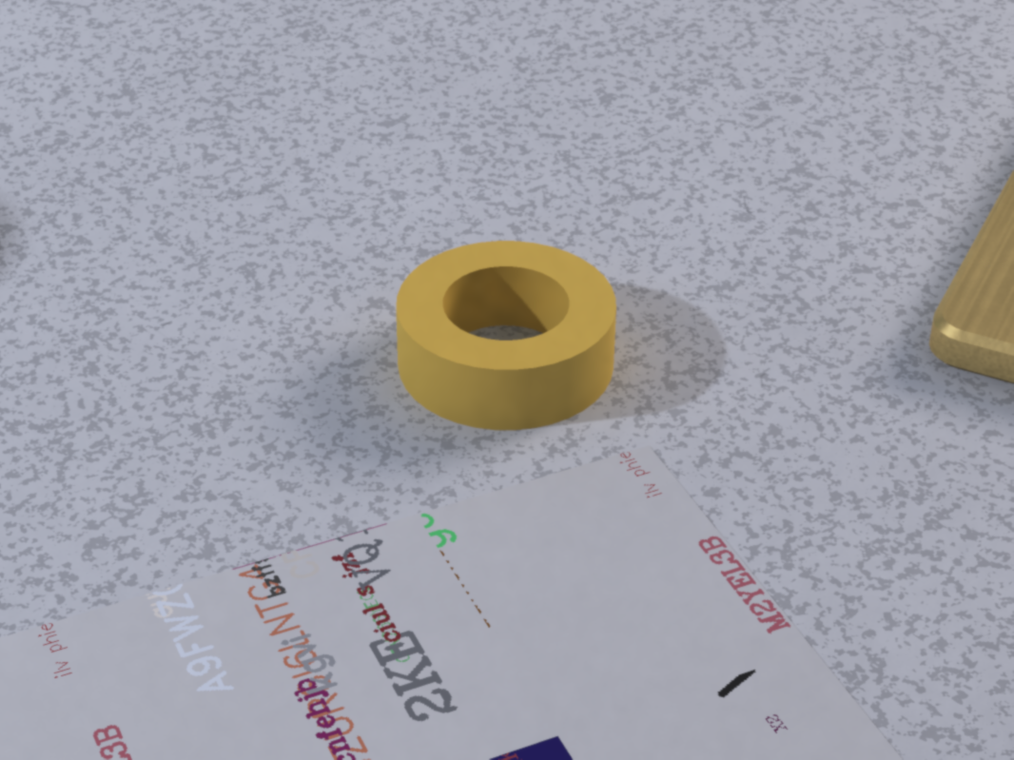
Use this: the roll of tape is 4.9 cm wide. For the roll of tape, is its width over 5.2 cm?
no
